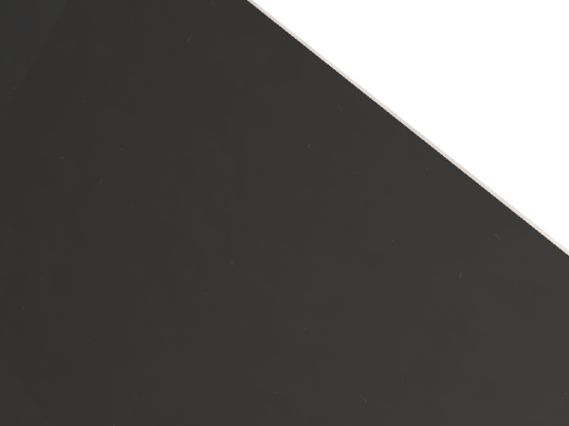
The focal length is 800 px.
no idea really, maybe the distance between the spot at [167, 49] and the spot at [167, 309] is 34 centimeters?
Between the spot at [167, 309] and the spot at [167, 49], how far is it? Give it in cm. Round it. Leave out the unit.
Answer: 43
